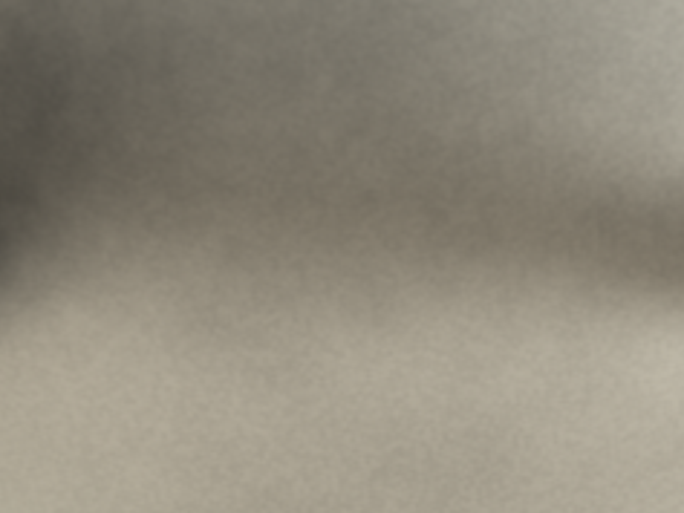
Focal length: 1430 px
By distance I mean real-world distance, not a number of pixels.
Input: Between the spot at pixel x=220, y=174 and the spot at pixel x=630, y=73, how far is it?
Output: 0.038 metres
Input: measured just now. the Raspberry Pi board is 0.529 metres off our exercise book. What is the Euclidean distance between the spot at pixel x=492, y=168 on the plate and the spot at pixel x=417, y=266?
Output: 0.012 metres
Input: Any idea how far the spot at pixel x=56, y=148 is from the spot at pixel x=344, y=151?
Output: 0.025 metres
